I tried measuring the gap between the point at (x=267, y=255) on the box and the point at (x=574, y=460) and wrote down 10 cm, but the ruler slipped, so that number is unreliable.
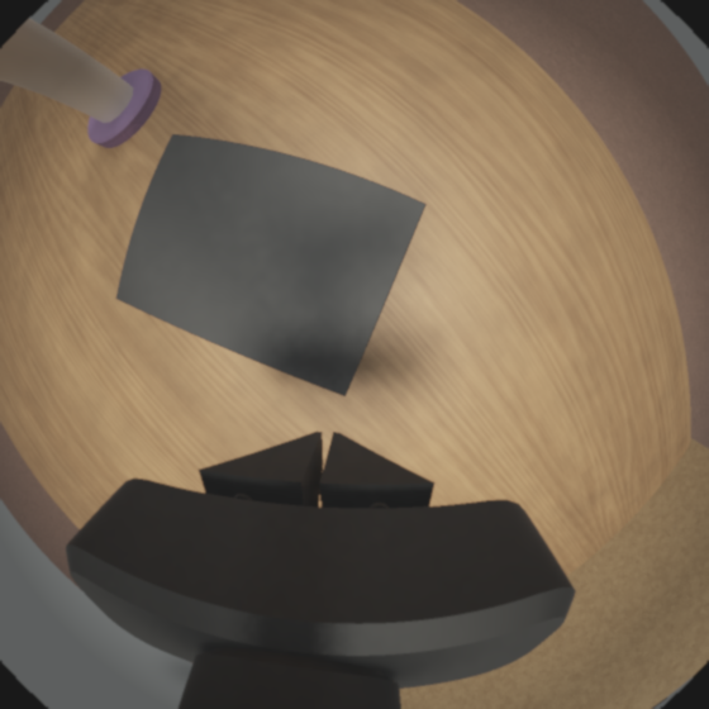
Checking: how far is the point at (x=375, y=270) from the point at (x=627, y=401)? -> Approximately 33.2 cm
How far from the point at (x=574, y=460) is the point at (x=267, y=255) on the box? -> Approximately 35.3 cm
